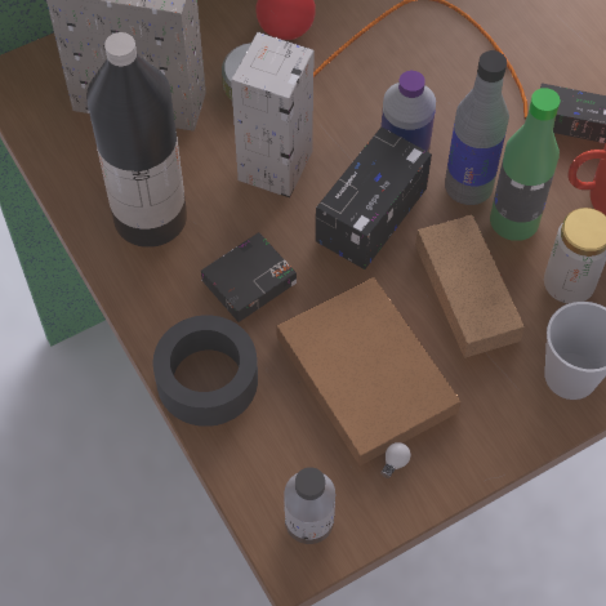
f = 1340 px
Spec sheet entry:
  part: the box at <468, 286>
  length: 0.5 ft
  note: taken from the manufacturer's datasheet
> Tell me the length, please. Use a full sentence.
The longest visible dimension of the box at <468, 286> is 0.5 ft.
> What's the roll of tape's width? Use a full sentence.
The width across the roll of tape works out to 0.3 ft.
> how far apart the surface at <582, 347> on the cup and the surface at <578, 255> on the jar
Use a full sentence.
Taking depth into account, the surface at <582, 347> on the cup and the surface at <578, 255> on the jar are 0.3 ft apart.
